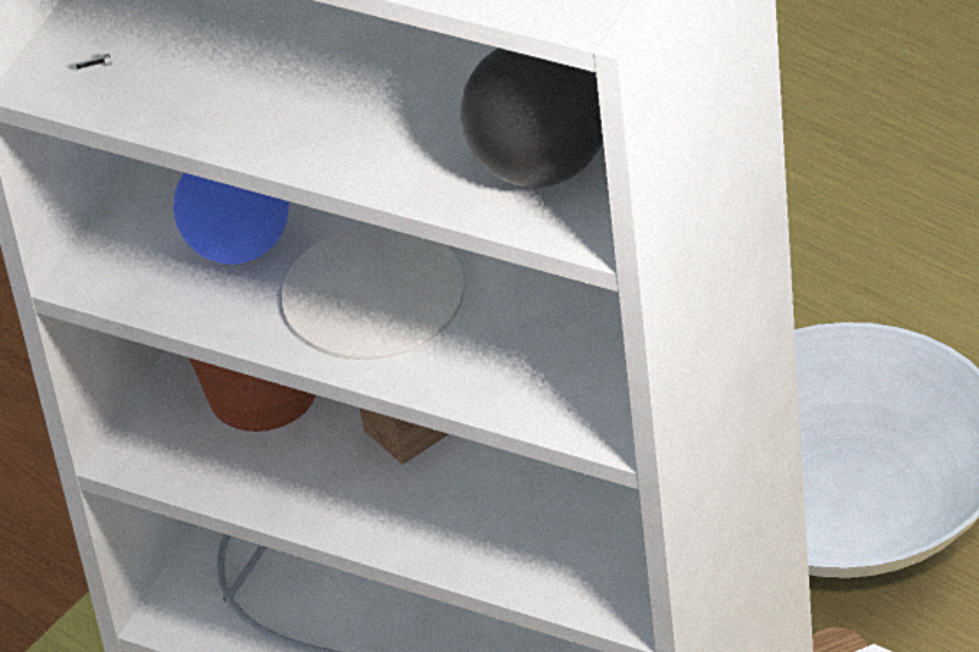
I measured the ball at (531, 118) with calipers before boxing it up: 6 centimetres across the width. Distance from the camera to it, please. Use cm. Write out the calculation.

Actual span = 6.0 cm (from the question)
Edge pixels: (461, 104), (602, 140)
Apparent span = sqrt((602 - 461)**2 + (140 - 104)**2) = 146 px
Focal length ~ 4170 px
Distance from the camera = focal length * actual span / apparent span = 4170 * 6.0 / 146 = 171.4 cm
